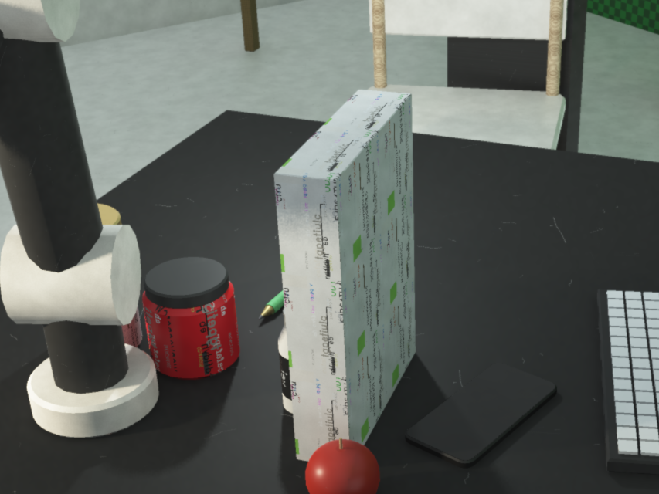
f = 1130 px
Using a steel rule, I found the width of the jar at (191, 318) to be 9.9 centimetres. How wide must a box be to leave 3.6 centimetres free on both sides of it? That comes to 17.1 centimetres.
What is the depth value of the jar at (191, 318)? 122.7 centimetres.
